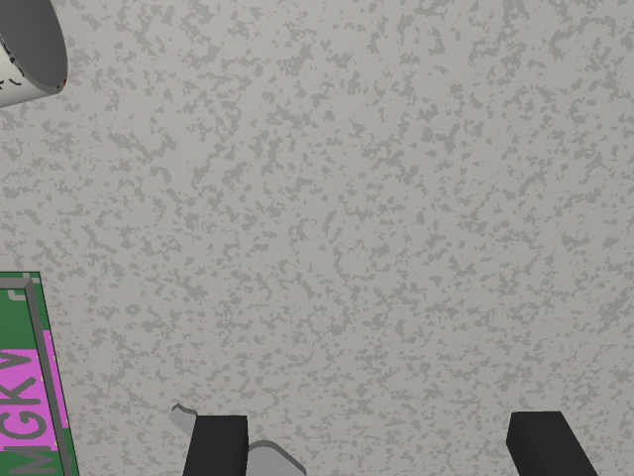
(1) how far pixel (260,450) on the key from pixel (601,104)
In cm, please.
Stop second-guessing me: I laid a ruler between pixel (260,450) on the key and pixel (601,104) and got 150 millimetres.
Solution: 15 centimeters
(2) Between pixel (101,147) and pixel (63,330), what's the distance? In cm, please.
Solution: 6 centimeters
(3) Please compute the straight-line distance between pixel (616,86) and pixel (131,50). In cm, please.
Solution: 12.6 centimeters
